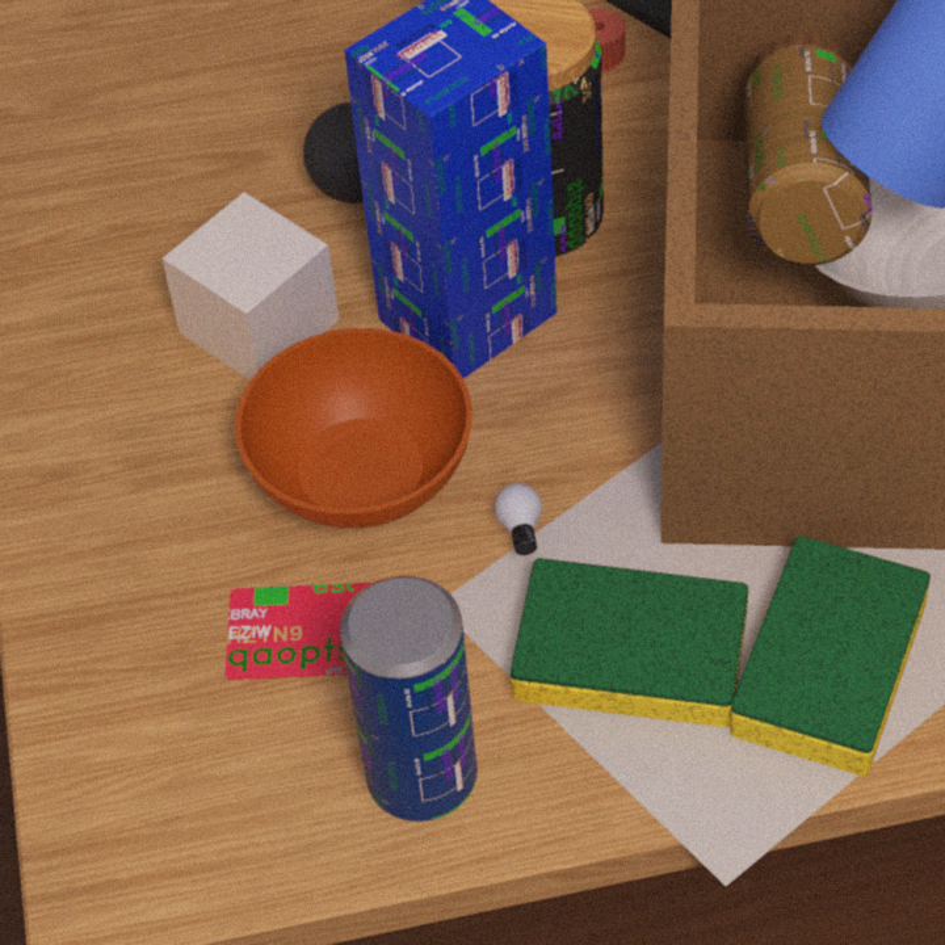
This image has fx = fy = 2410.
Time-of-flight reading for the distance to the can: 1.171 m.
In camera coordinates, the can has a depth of 1.171 m.
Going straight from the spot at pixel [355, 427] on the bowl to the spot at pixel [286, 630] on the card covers 0.145 m.
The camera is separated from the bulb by 1.368 m.
